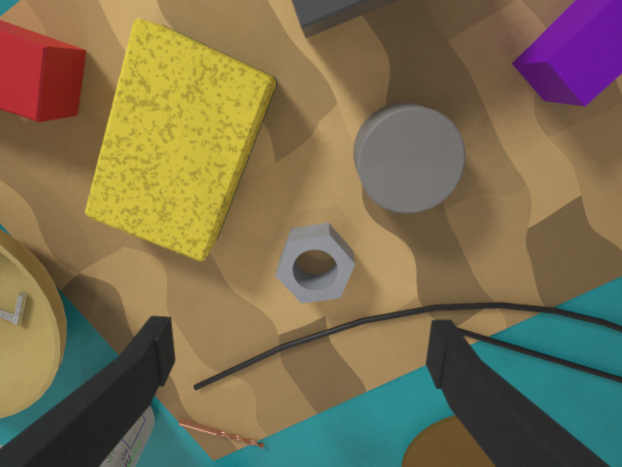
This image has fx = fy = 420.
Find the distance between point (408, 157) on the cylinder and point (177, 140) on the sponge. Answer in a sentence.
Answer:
My estimate is 0.108 m.
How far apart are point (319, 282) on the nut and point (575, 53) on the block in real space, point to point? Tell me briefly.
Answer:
Around 0.162 m.
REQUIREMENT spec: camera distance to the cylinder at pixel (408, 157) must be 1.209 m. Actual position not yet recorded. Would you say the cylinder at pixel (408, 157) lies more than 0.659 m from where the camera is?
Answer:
No
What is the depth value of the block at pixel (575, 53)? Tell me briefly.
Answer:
Maybe 0.177 m.
